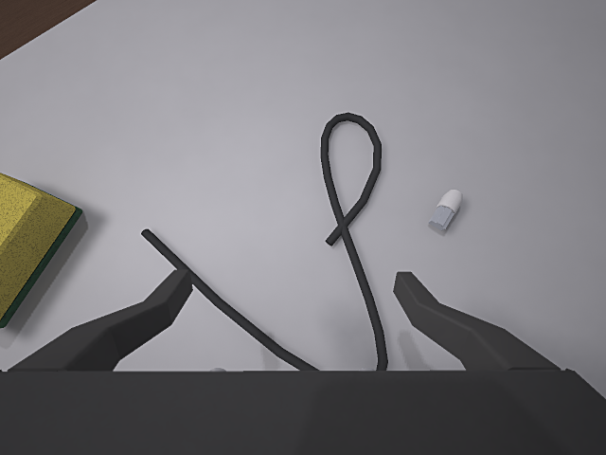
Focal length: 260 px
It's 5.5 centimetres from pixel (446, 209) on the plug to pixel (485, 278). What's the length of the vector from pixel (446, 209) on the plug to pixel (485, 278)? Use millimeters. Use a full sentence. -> Measured in 3D, the distance from pixel (446, 209) on the plug to pixel (485, 278) is 55 millimeters.
